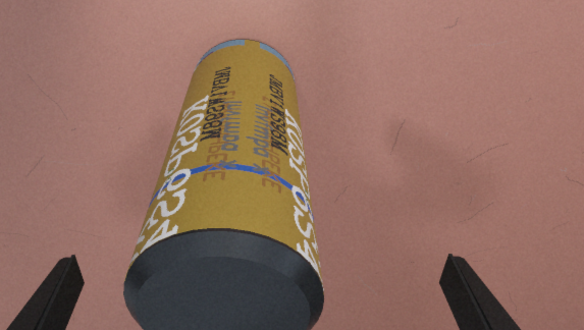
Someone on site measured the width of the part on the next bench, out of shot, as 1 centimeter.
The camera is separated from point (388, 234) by 29 centimeters.
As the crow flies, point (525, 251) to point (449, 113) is 13 centimeters.
